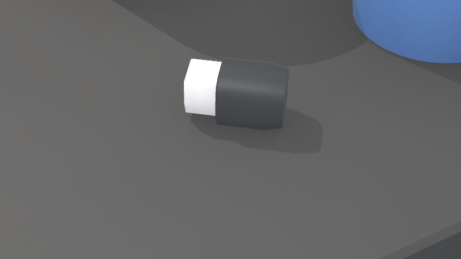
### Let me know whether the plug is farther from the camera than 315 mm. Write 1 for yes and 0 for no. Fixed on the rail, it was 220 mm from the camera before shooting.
0

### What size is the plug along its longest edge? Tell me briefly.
25 mm end to end.

